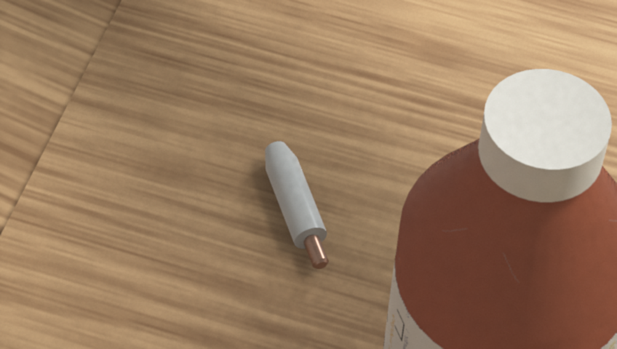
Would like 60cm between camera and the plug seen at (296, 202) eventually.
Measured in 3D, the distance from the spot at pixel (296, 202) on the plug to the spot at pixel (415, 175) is 4.6cm.
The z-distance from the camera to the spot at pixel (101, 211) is 62.7cm.
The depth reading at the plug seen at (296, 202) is 61.8cm.
